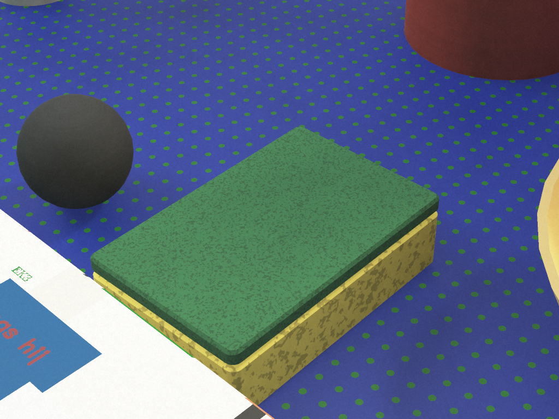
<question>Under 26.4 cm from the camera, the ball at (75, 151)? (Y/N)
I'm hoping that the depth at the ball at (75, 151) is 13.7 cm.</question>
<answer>N</answer>
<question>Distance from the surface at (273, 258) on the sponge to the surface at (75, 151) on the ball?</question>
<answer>9 cm</answer>
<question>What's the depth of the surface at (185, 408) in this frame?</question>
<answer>19.9 cm</answer>
